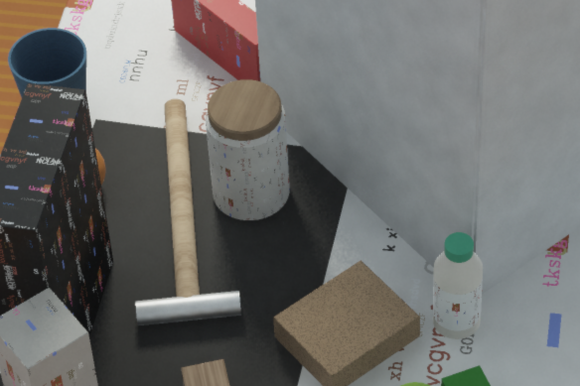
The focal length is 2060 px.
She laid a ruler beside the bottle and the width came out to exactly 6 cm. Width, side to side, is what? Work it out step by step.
True size ≈ 6.0 cm (as stated)
Answer: 6.0 cm
